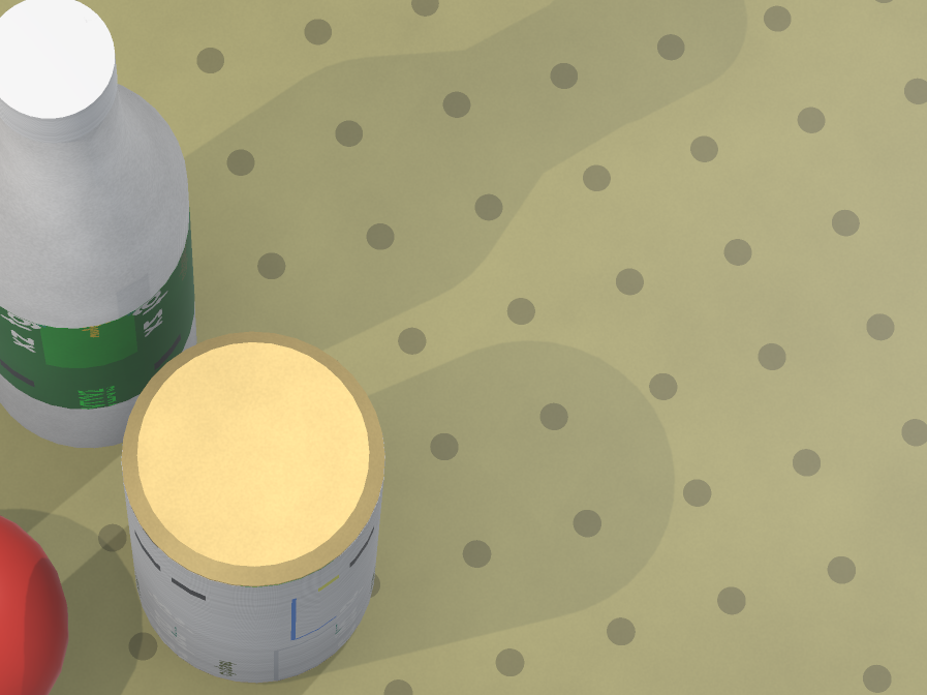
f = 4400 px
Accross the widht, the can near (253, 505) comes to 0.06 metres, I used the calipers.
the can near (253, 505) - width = 0.06 metres.
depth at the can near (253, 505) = 1.02 metres.
